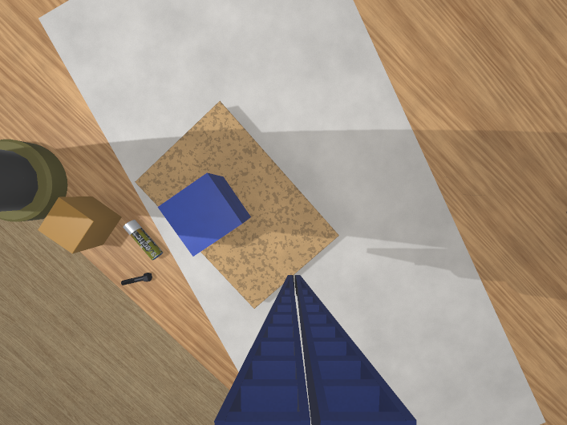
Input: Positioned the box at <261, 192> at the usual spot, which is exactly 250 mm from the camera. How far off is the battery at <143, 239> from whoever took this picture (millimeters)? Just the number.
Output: 266
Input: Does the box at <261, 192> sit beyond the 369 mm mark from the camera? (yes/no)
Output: No.
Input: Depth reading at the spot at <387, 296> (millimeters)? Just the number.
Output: 282
